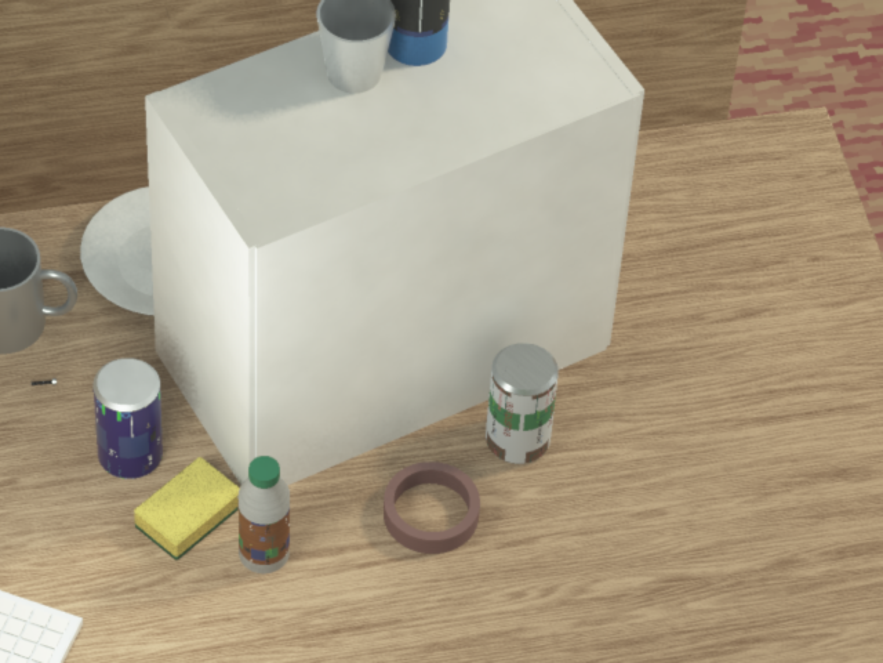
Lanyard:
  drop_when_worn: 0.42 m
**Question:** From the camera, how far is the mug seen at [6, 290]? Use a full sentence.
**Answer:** Along the camera's viewing axis, the mug seen at [6, 290] is 3.32 m out.

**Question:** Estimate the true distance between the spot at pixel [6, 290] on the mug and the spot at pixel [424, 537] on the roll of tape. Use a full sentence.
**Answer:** A straight line from the spot at pixel [6, 290] on the mug to the spot at pixel [424, 537] on the roll of tape would be 0.49 m long.

